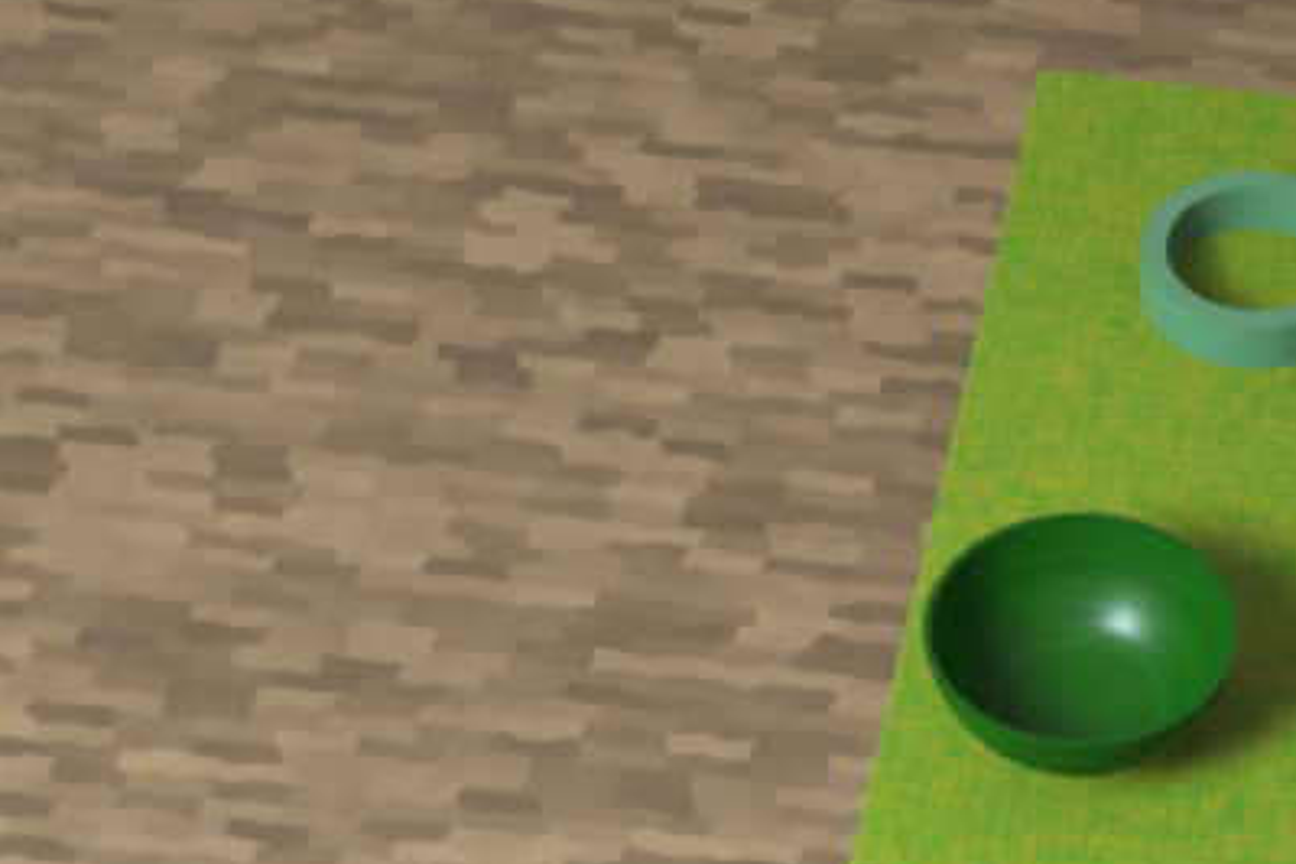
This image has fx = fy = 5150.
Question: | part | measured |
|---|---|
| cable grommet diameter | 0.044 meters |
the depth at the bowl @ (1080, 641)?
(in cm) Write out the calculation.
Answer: Physical span ≈ 12.1 cm
Endpoints: (924, 644), (1235, 644)
Span in the image = 1235 − 924 = 311 px
Depth = focal length × physical span ÷ span in the image = 5150 × 12.1 ÷ 311 = 200.4 cm
